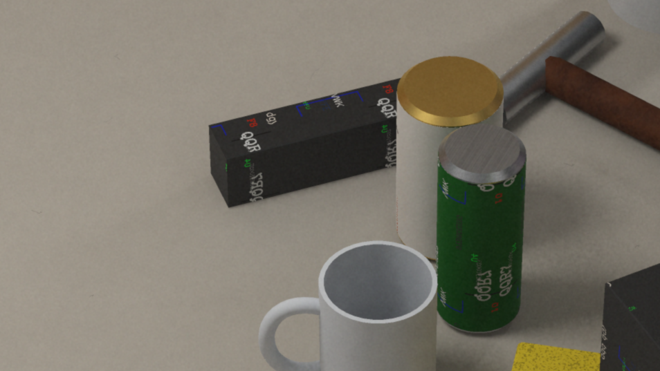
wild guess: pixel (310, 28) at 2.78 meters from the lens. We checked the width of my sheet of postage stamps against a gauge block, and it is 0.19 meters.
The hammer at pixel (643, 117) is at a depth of 2.21 meters.
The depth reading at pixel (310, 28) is 2.32 meters.
